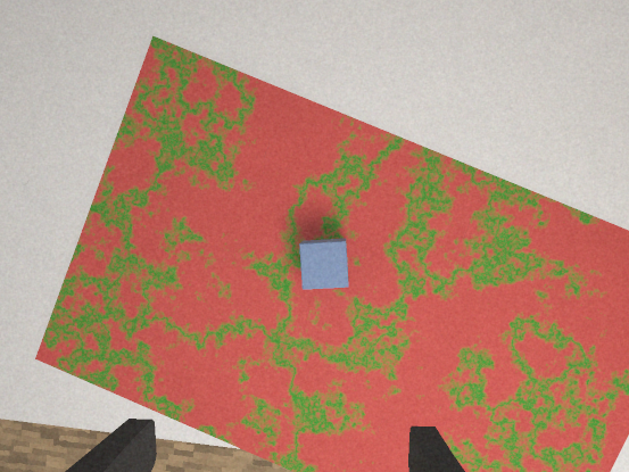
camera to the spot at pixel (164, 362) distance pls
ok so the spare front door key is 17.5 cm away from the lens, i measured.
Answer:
43.1 cm
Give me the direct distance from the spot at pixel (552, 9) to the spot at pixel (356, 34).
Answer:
16 cm
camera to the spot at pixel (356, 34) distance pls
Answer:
40.4 cm
